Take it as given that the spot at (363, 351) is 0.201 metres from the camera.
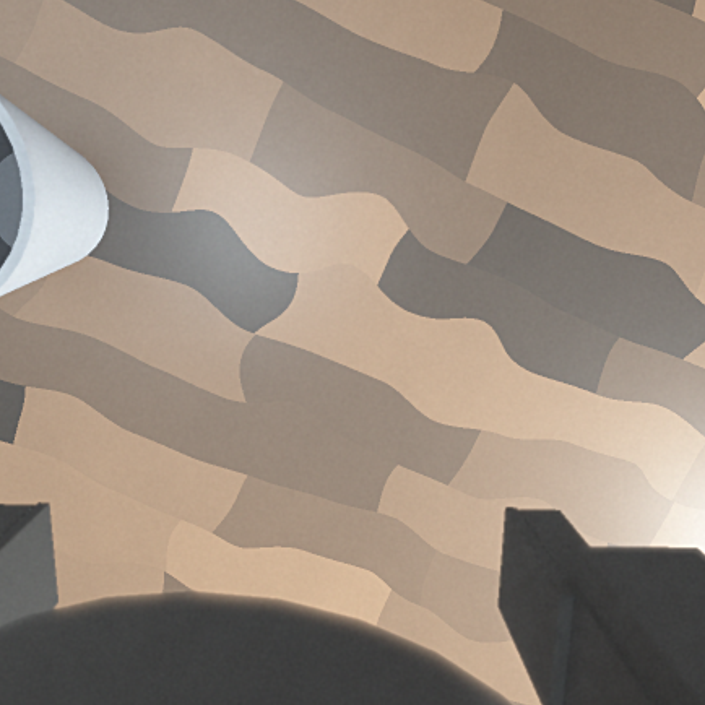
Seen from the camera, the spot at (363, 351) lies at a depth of 0.201 metres.
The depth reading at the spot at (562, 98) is 0.192 metres.
